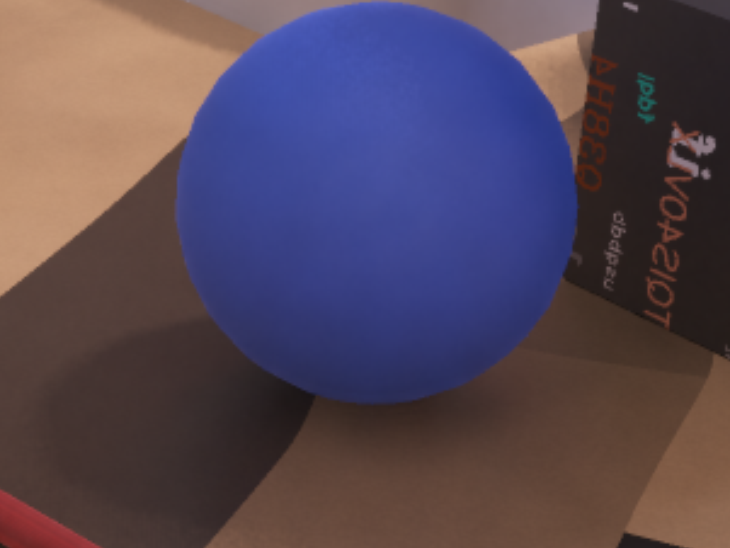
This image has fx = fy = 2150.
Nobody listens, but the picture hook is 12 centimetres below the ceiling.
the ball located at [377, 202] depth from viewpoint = 27.7 centimetres
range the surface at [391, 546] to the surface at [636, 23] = 9.7 centimetres
